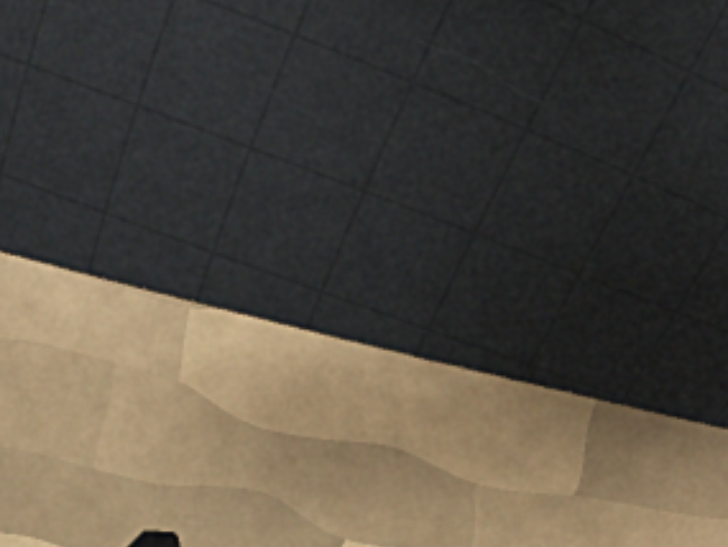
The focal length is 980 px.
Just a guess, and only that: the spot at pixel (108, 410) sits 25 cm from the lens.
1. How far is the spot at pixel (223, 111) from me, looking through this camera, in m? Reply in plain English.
About 0.126 m.
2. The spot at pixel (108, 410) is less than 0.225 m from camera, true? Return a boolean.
True
